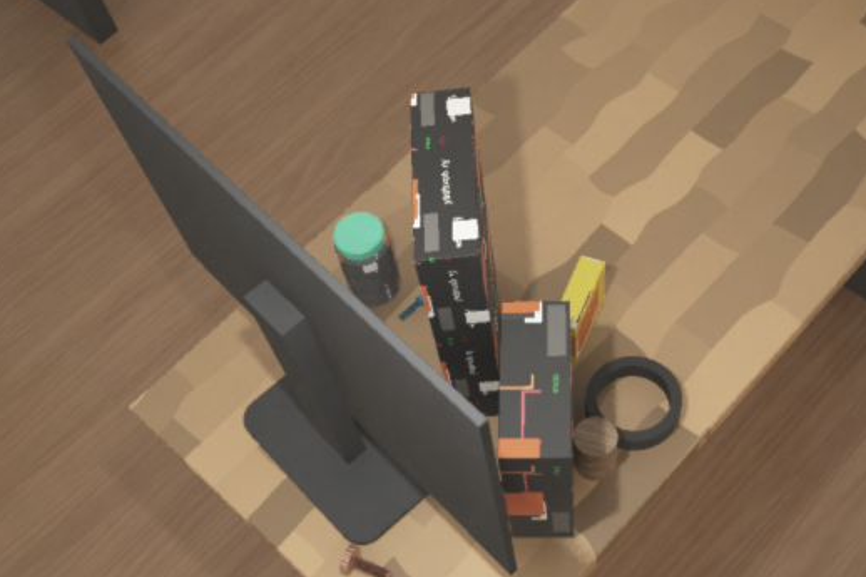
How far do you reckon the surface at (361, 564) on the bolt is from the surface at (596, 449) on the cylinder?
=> about 0.259 m
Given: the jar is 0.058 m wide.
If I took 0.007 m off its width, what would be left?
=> 0.051 m
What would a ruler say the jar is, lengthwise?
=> about 0.109 m
